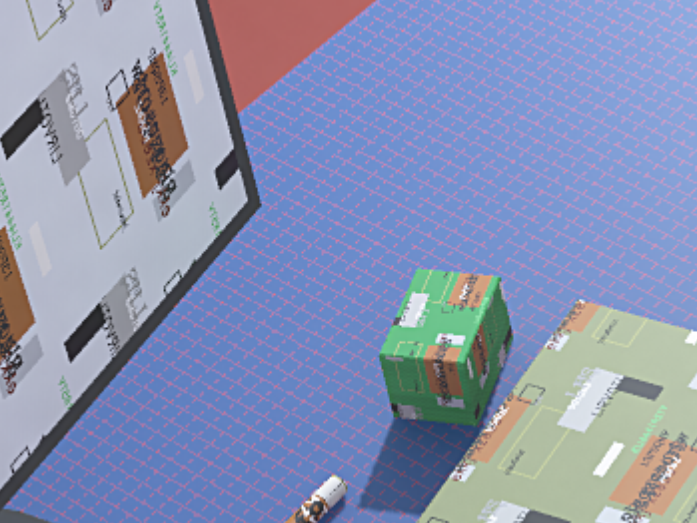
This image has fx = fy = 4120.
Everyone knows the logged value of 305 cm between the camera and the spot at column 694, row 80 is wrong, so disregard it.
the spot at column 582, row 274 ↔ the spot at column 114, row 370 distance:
27 cm
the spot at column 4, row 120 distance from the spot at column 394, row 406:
30 cm
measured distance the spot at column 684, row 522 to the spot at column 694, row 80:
37 cm
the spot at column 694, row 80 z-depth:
213 cm
